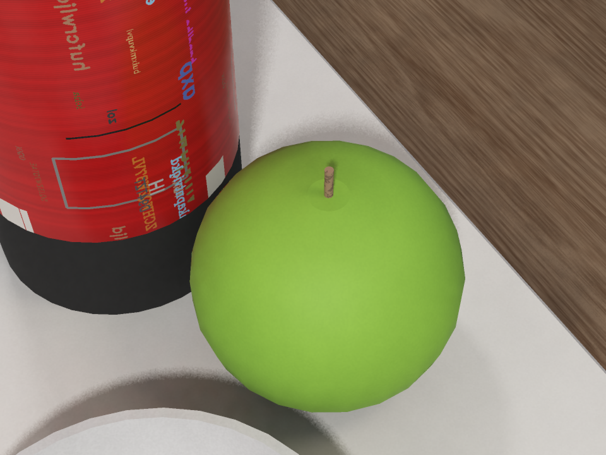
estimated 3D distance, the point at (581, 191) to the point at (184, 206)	136.5 cm
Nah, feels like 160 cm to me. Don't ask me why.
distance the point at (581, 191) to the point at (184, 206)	136.5 cm
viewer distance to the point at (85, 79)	26.9 cm
